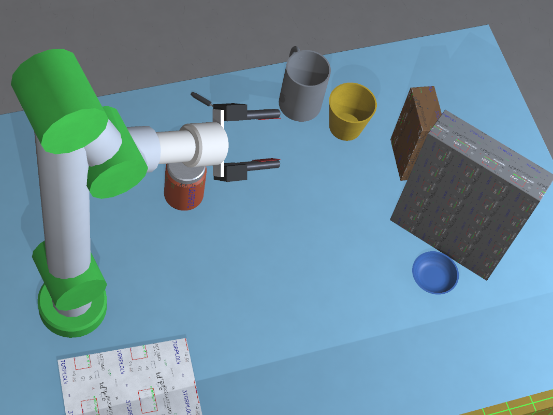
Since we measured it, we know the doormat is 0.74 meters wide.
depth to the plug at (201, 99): 2.11 meters
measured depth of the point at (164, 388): 1.82 meters
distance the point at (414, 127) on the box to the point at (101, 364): 0.67 meters
